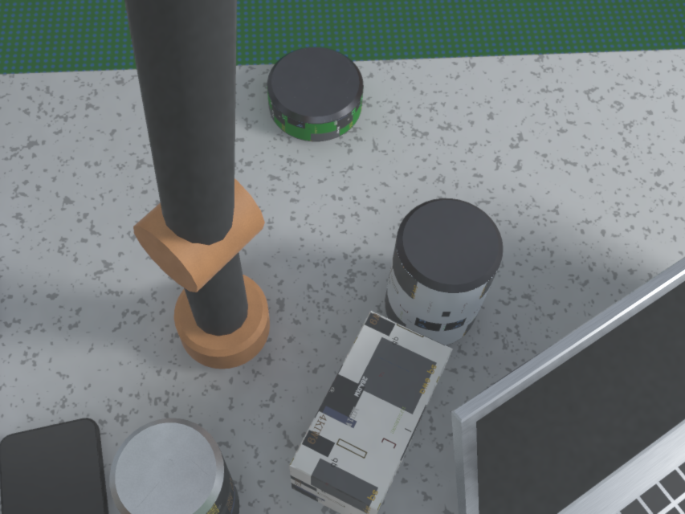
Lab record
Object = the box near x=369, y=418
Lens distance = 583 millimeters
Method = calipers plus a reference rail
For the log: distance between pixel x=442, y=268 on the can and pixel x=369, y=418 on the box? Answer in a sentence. I get 120 millimeters.
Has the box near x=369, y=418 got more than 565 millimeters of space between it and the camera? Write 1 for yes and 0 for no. 1
